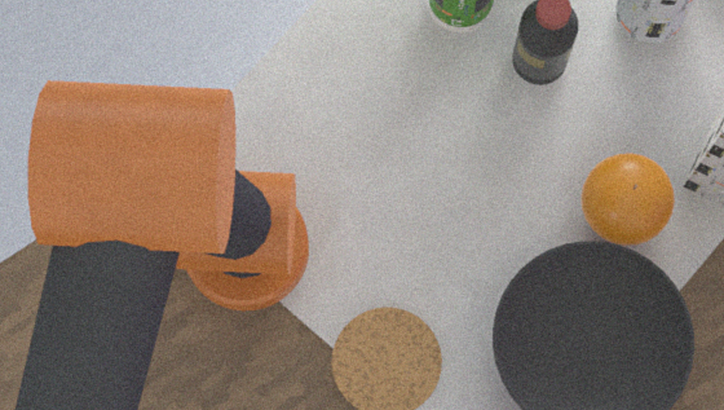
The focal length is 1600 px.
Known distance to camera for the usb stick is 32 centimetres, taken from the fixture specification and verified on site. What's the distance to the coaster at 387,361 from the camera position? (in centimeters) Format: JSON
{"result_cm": 144.7}
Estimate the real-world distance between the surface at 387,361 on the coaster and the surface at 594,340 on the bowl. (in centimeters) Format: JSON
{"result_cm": 18.9}
